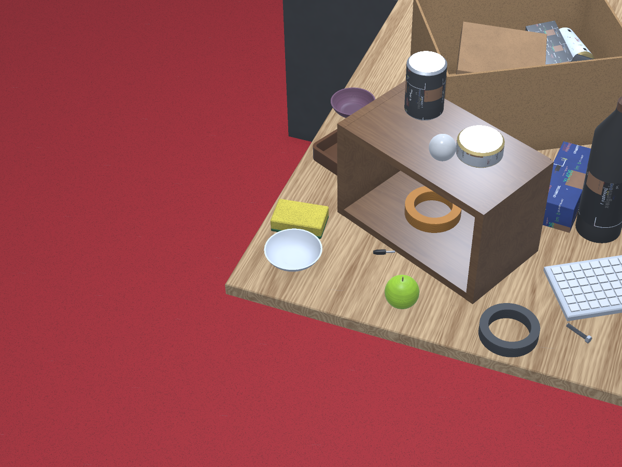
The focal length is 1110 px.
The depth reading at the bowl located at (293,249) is 2.1 meters.
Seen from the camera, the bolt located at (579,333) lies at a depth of 2 meters.
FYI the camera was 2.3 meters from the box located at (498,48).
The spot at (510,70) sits 2.2 meters from the camera.
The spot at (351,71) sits 3.5 meters from the camera.
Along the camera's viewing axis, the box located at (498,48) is 2.3 meters out.
